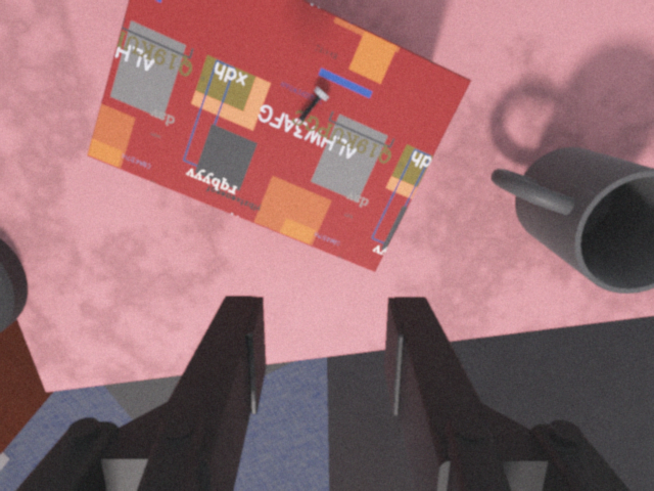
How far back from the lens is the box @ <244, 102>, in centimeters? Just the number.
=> 22.1
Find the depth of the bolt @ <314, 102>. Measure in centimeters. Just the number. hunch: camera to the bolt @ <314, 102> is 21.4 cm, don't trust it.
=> 21.6
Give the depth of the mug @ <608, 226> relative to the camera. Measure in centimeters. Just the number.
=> 33
